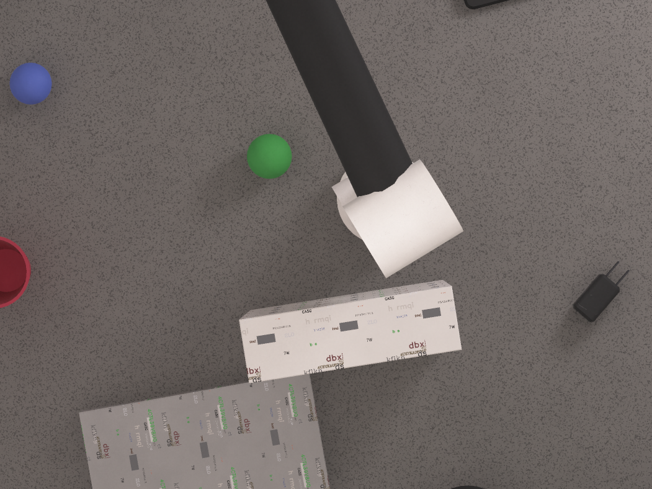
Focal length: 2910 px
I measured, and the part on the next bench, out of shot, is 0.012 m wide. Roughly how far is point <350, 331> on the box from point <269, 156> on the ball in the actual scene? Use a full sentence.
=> The segment joining point <350, 331> on the box and point <269, 156> on the ball has a length of 0.29 m.
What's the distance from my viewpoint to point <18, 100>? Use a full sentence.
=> The z-distance from the camera to point <18, 100> is 2.76 m.
